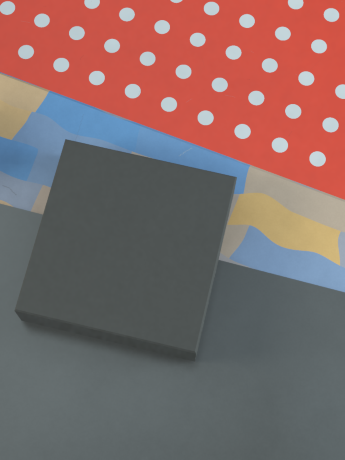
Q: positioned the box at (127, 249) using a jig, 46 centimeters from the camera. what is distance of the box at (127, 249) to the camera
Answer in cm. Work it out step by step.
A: Depth = 46.0 cm (your figure)
No estimate is needed, so the answer is 46.0 cm.
